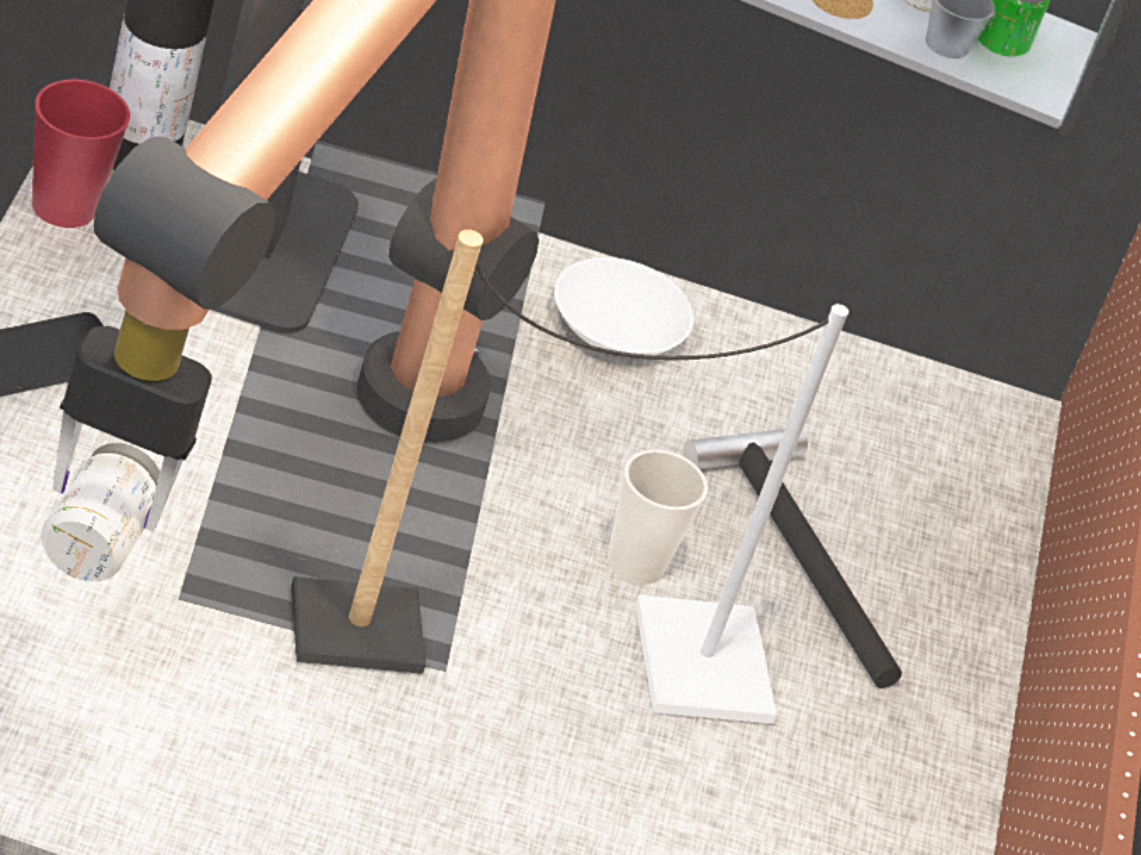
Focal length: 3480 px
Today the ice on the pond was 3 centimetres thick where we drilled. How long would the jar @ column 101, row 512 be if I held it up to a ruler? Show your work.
Distance from the camera ≈ 257.2 cm
Endpoints: (66, 572), (139, 450)
Apparent size = √((139 − 66)² + (572 − 450)²) = 142 px
Real size = distance from the camera × apparent size ÷ focal length = 257.2 × 142 ÷ 3480 = 10.5 cm
